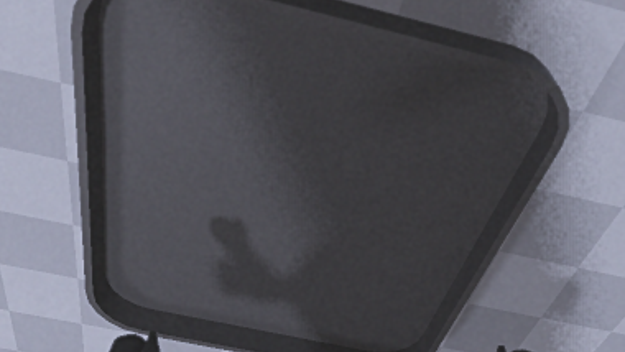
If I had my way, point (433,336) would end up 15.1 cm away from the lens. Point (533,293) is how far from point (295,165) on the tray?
11.1 cm
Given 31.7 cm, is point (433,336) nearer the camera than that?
yes
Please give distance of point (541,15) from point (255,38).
7.9 cm
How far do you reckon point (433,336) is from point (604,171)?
9.2 cm
